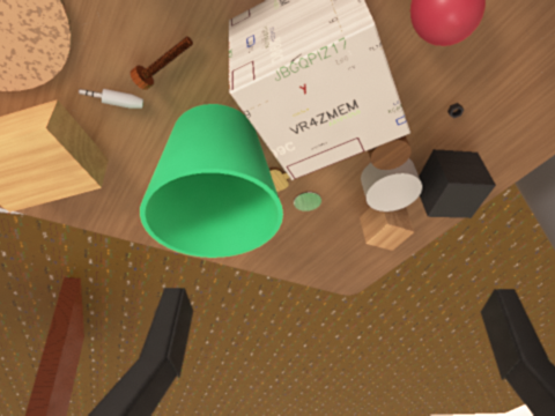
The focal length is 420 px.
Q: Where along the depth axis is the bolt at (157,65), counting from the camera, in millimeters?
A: Maybe 260mm.
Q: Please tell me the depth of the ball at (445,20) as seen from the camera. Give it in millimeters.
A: Depth: 219mm.
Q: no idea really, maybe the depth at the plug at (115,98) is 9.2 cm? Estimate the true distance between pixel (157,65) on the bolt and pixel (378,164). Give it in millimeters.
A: About 157mm apart.
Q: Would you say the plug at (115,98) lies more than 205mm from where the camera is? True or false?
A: true
